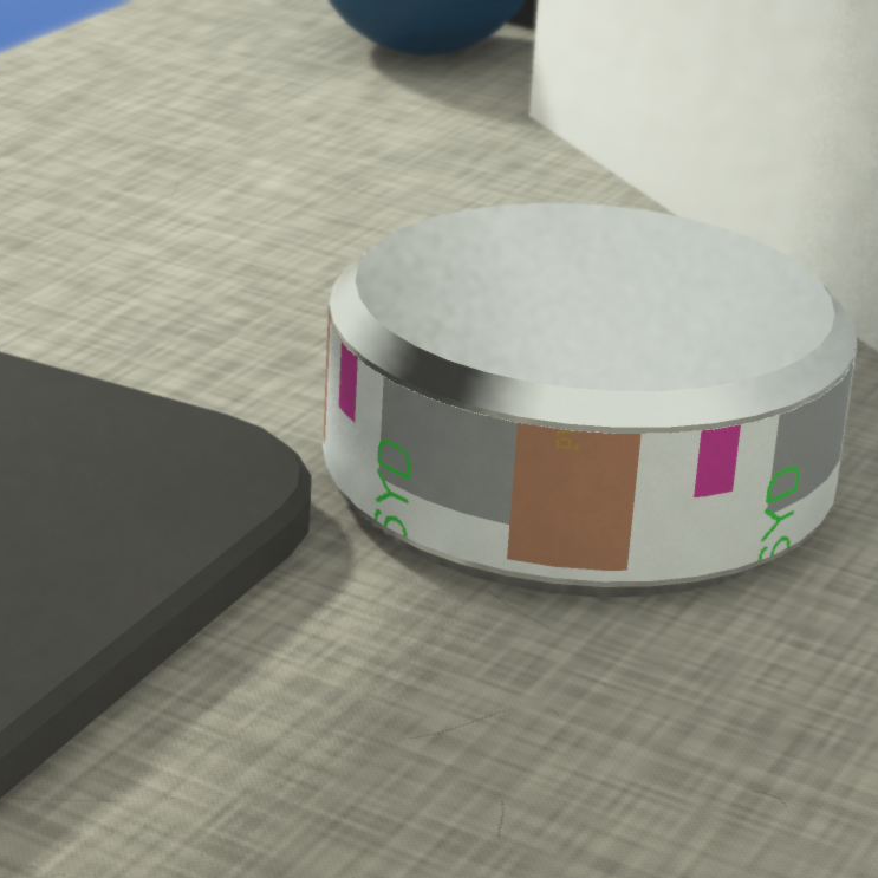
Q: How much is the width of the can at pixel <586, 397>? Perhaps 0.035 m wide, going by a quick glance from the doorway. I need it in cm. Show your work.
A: Depth ≈ 40.2 cm
Opposite edges: (325, 379), (845, 419)
Span in pixels = √((845 − 325)² + (419 − 379)²) = 522 px
Focal length ≈ 2540 px
True span = depth × span in pixels ÷ focal length = 40.2 × 522 ÷ 2540 = 8.3 cm
